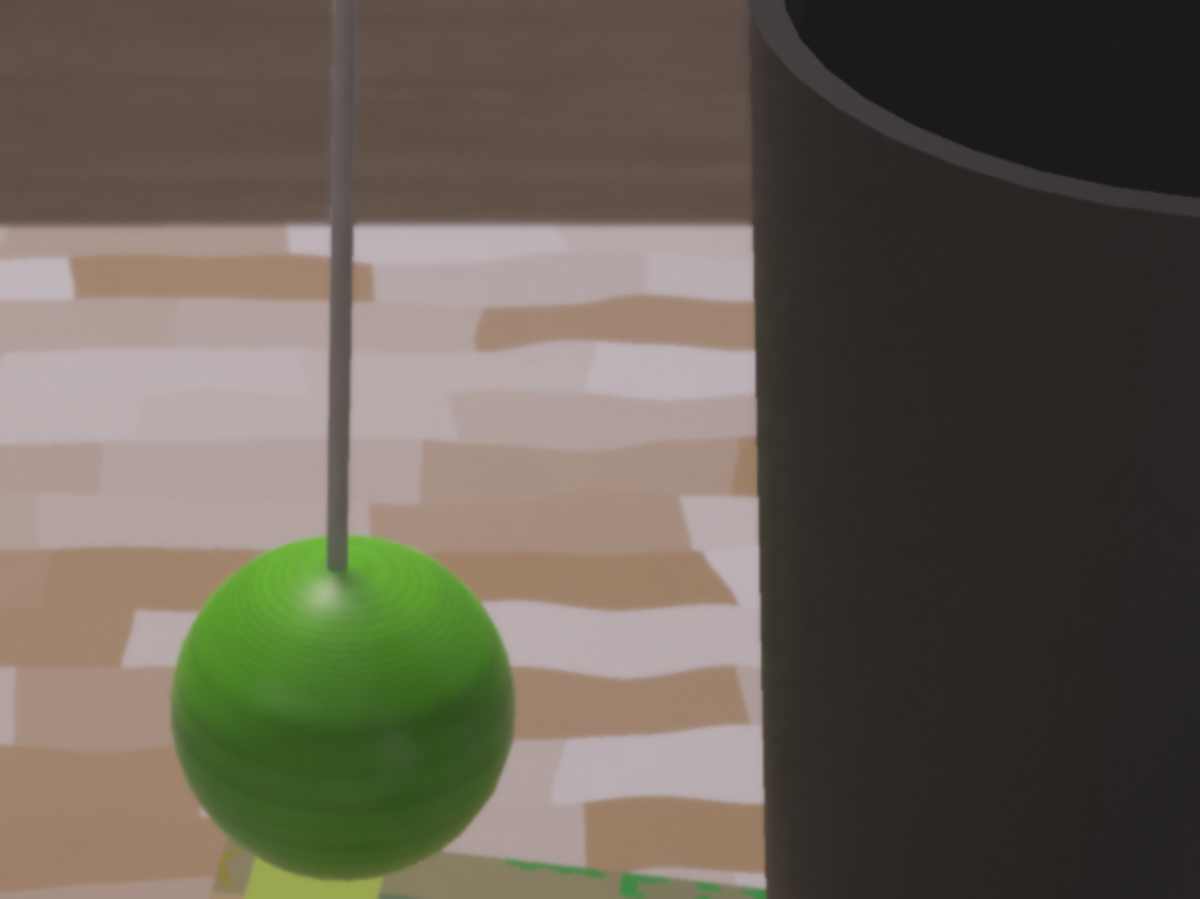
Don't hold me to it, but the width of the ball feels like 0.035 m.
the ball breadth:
0.039 m
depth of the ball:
0.338 m
